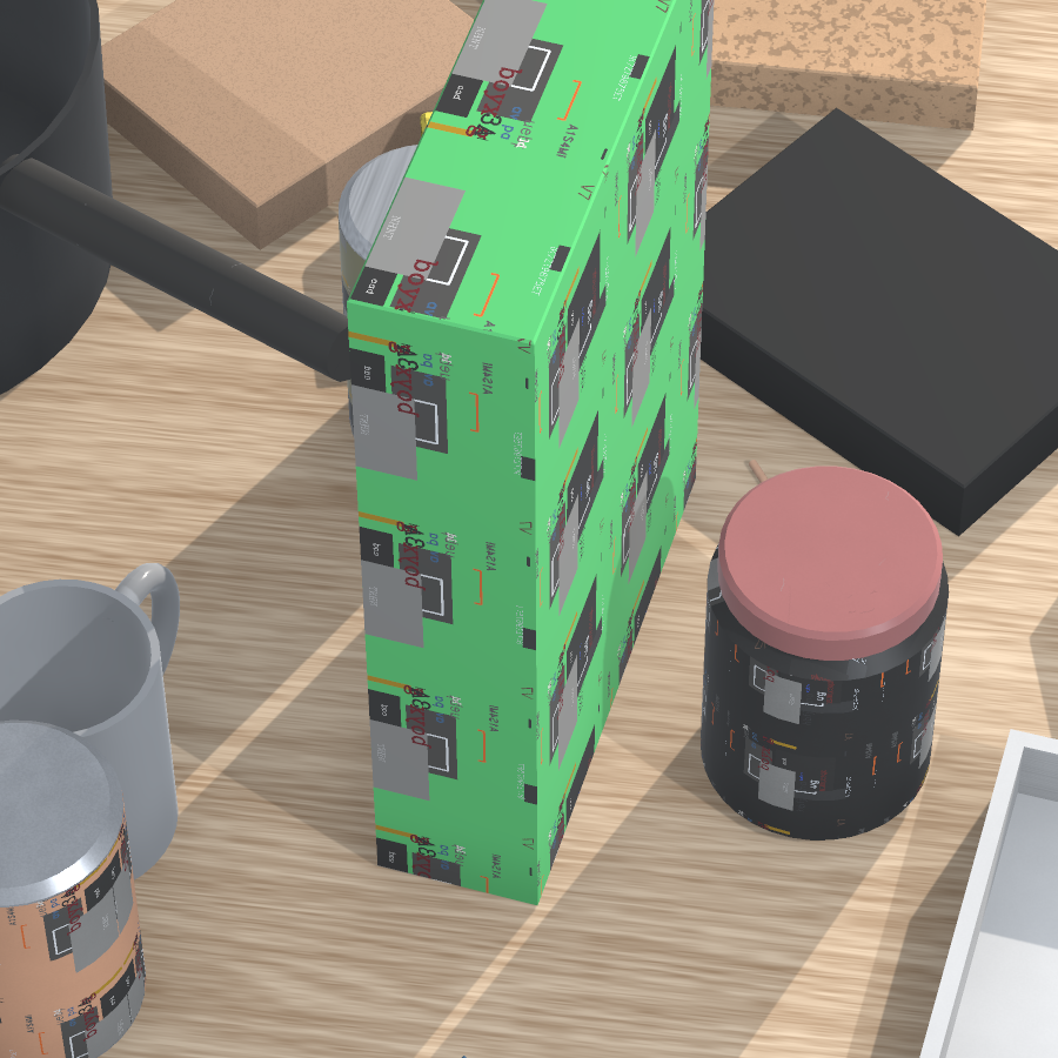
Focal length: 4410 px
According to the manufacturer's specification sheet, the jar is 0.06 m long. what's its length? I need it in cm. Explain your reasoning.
True span ≈ 6.0 cm (given)
No estimate is needed, so the answer is 6.0 cm.
